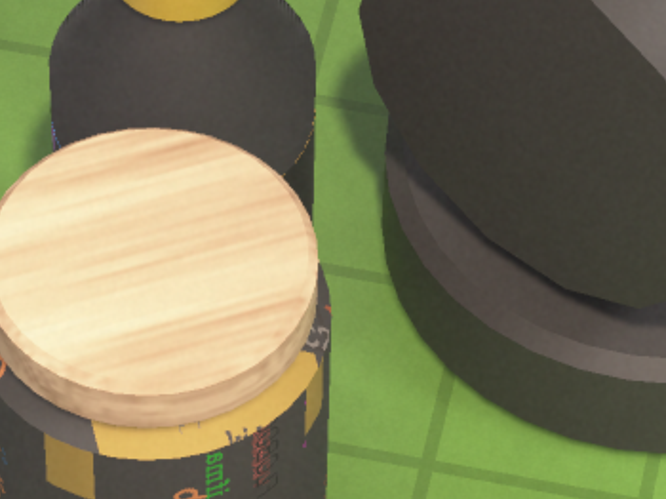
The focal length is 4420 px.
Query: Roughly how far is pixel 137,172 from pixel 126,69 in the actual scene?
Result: about 3.1cm
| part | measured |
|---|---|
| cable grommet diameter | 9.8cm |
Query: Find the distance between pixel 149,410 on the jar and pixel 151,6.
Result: about 9cm
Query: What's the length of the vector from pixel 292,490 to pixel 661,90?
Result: about 11.3cm
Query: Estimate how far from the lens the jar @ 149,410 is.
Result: about 88.1cm
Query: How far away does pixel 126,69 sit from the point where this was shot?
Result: about 93cm
